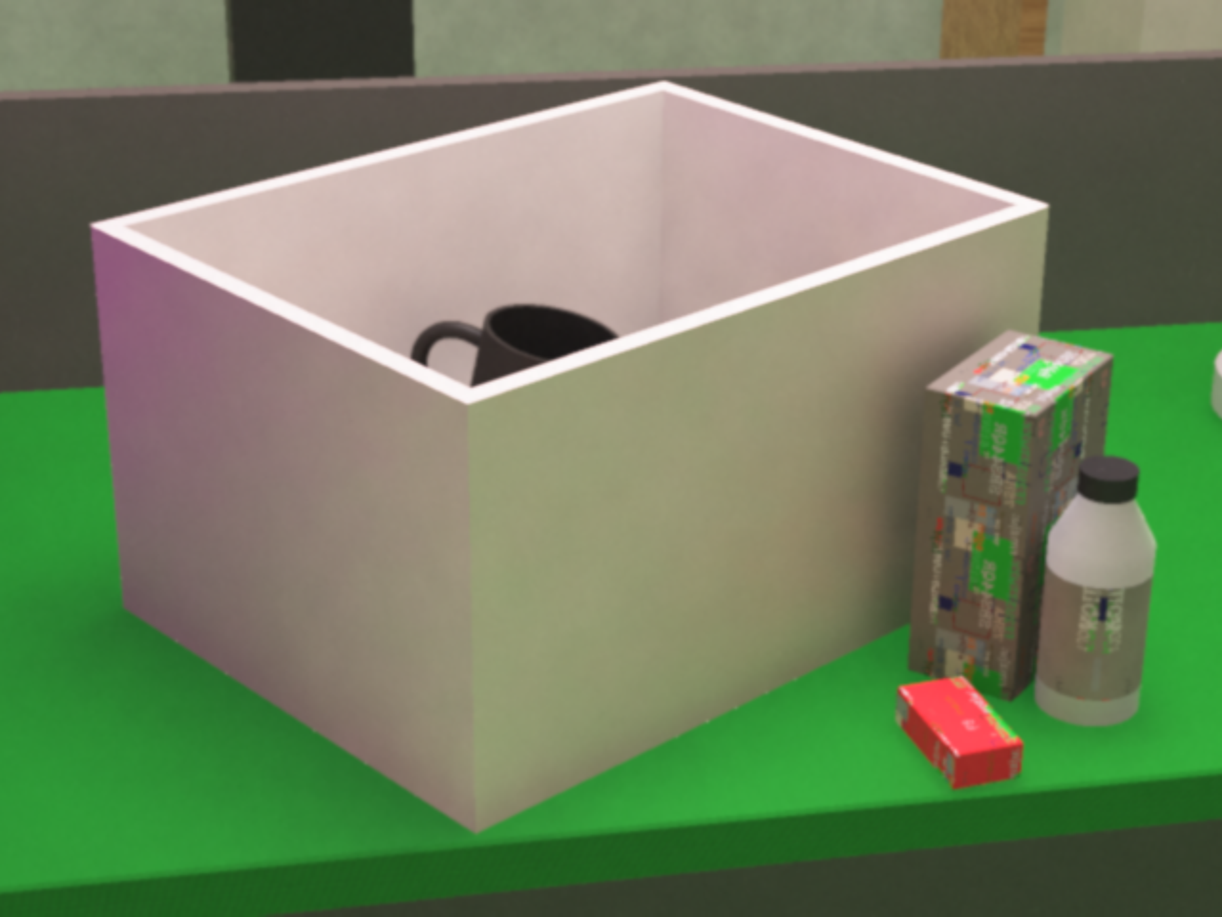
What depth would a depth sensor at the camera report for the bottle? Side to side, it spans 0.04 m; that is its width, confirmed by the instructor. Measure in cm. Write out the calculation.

Actual span = 4.0 cm, as given
Edges: (1045, 585), (1150, 595)
Span in the image = sqrt((1150 - 1045)^2 + (595 - 585)^2) = 105 px
Focal length: about 2520 px
Depth = focal length * actual span / span in the image = 2520 * 4.0 / 105 = 96.0 cm
